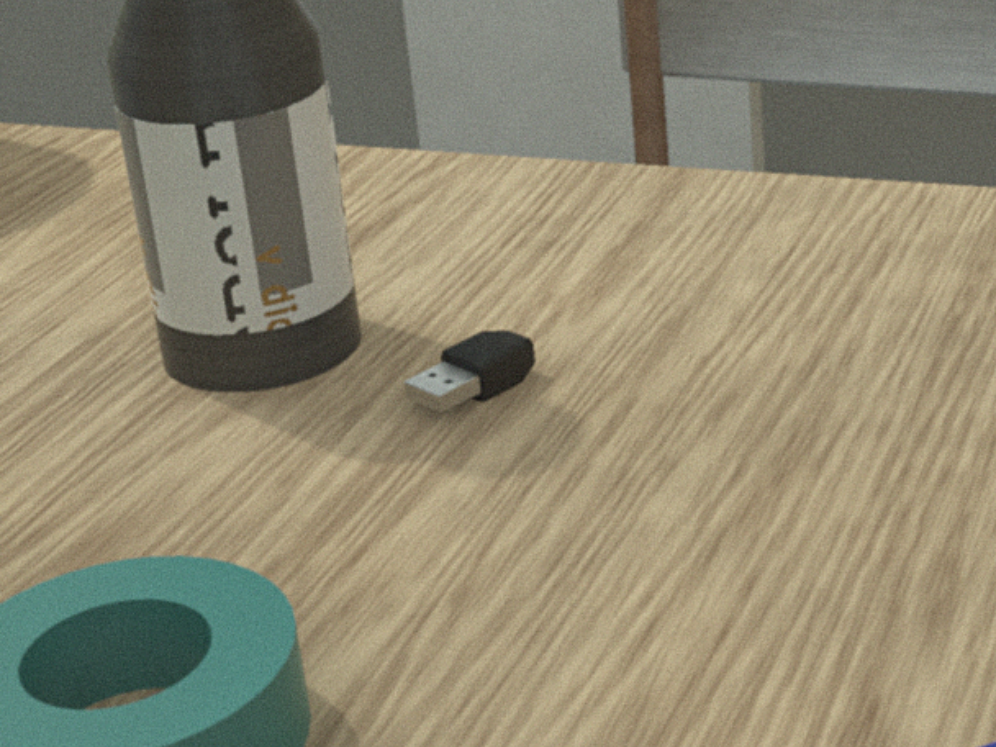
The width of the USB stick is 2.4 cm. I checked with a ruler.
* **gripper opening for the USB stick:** 2.4 cm
